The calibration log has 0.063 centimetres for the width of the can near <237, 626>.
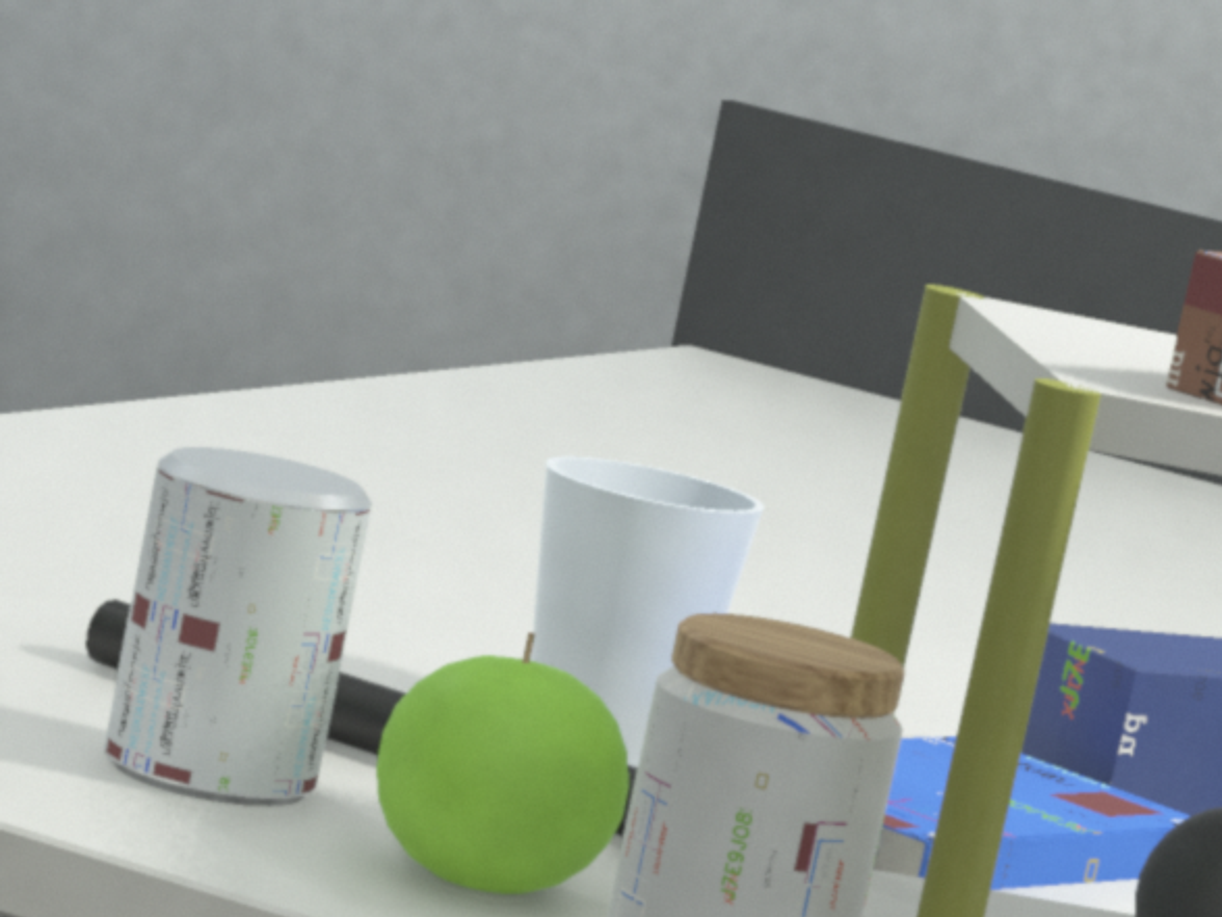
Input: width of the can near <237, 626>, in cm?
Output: 0.063 centimetres can't be right. It looks like about 7 centimetres.
